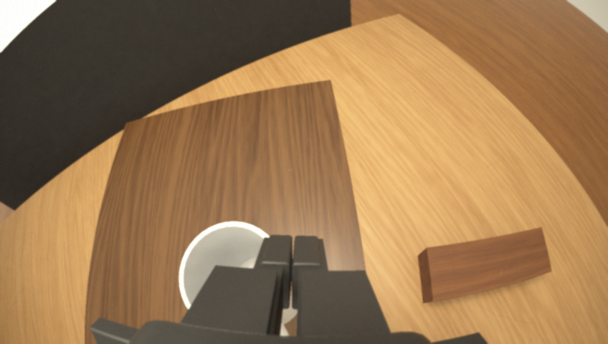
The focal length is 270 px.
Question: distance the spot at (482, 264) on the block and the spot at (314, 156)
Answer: 19.4 centimeters

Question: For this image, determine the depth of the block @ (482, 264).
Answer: 18 centimeters

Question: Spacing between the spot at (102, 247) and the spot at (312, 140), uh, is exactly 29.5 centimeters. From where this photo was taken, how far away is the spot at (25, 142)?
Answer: 41.4 centimeters

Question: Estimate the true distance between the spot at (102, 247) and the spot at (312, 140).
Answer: 29.5 centimeters

